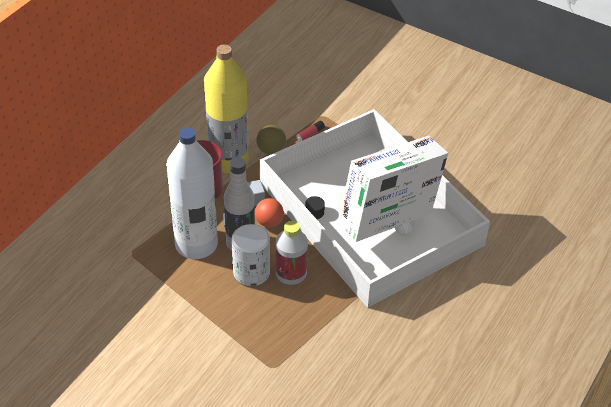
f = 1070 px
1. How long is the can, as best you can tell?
0.12 meters
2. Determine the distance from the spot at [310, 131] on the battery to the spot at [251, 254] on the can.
0.46 meters
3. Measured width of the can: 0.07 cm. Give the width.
I think there's been a mix-up: it looks like 0.07 meters, not 0.07 cm.
